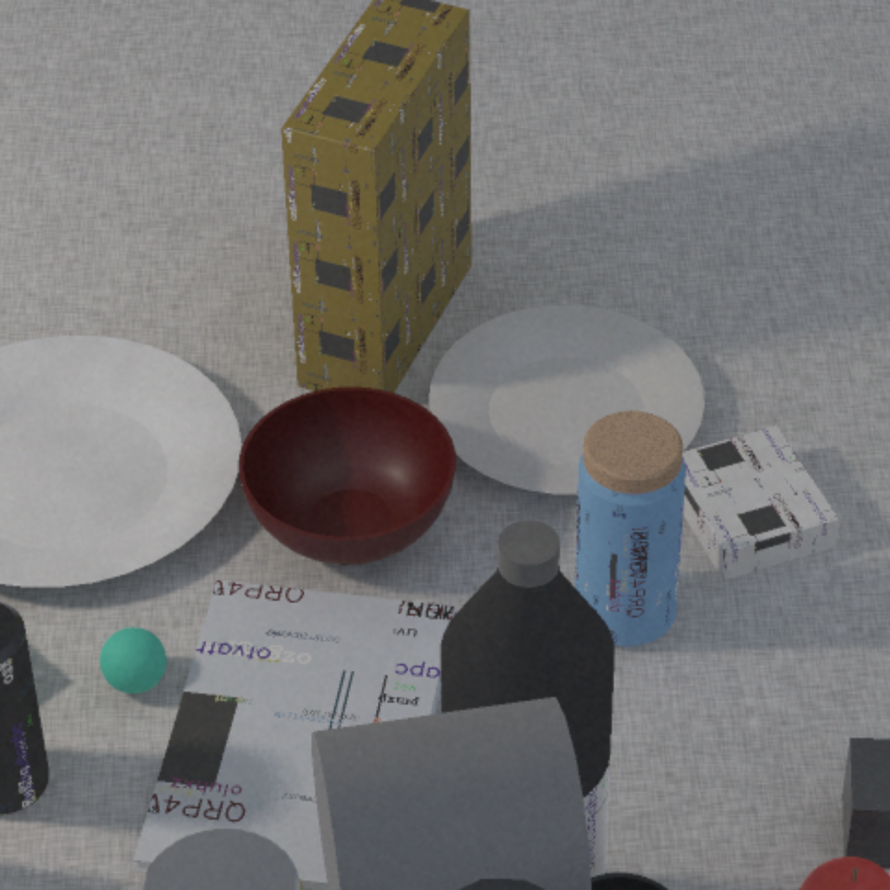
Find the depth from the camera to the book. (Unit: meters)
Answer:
1.73
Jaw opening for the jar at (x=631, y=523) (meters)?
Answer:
0.06
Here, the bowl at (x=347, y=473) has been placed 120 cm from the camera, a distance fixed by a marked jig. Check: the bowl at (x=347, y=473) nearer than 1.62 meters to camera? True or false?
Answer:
True.
